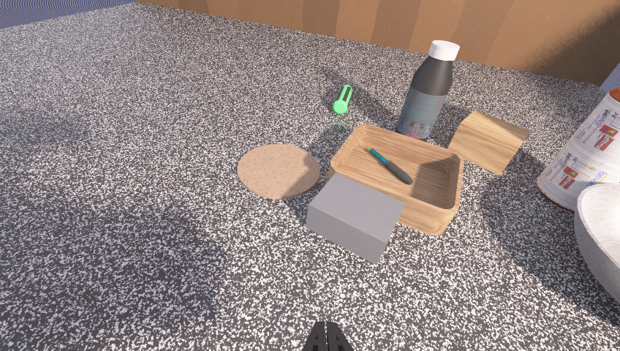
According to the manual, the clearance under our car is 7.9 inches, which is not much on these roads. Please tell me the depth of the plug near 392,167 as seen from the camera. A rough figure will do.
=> about 13 inches
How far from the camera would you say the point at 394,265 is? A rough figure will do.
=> about 9 inches
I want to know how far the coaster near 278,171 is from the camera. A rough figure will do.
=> about 12 inches
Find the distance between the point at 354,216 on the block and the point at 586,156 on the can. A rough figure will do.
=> about 10 inches
